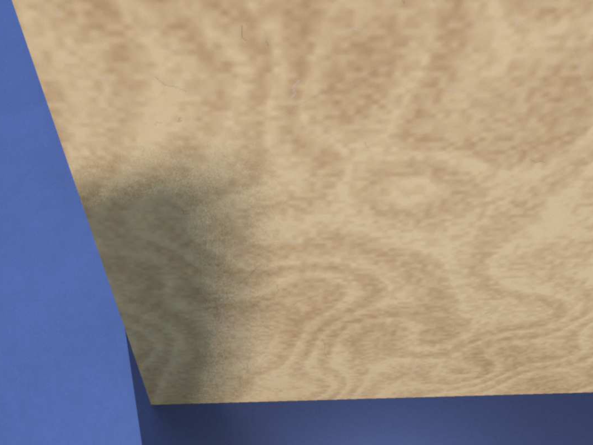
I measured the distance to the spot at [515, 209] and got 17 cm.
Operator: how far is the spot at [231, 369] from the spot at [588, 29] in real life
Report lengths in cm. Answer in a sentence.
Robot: I get 15.8 centimetres.
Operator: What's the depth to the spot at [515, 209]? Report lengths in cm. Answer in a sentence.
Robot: That's 17 centimetres.
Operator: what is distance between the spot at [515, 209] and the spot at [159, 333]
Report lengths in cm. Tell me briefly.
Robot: 10.6 centimetres
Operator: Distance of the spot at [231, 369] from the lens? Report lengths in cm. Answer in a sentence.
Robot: That's 24.3 centimetres.
